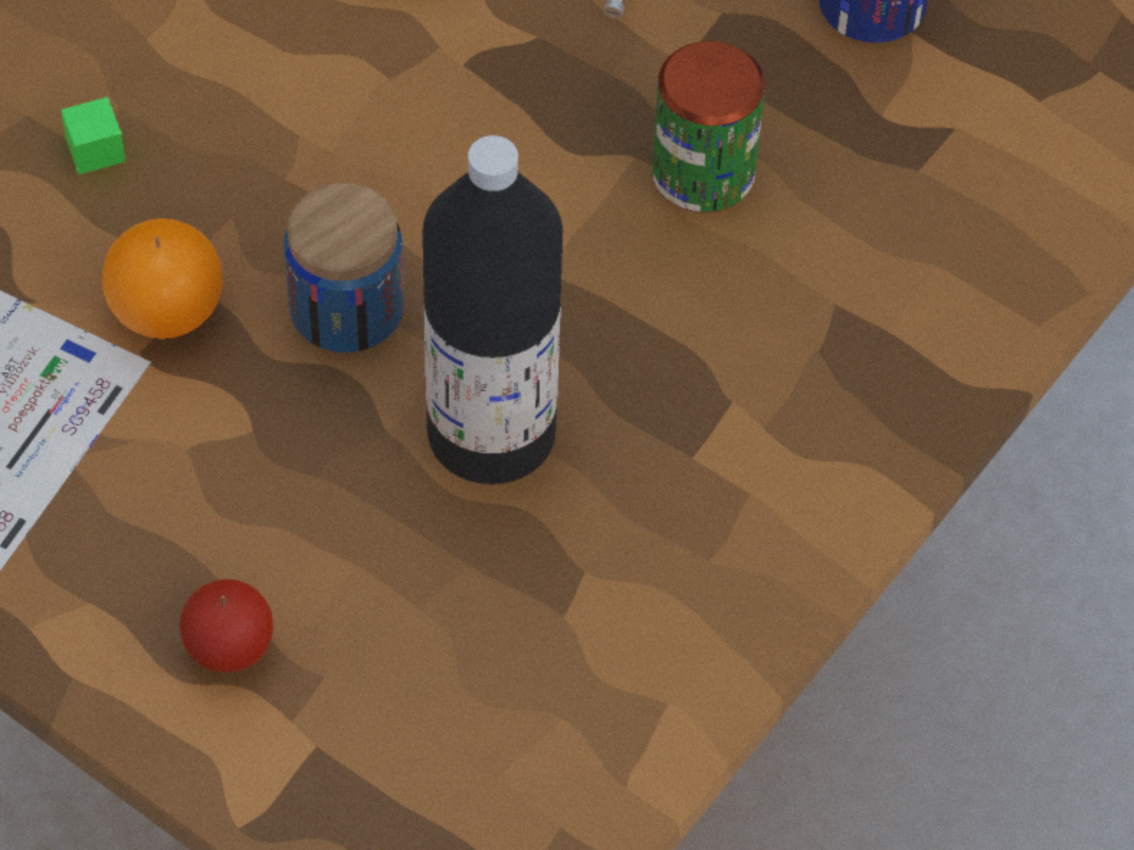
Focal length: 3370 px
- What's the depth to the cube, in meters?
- approximately 2.4 meters
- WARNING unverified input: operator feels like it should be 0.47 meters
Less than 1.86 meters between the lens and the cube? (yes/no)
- no
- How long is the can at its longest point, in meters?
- approximately 0.12 meters
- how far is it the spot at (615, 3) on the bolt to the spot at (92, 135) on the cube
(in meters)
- approximately 0.4 meters
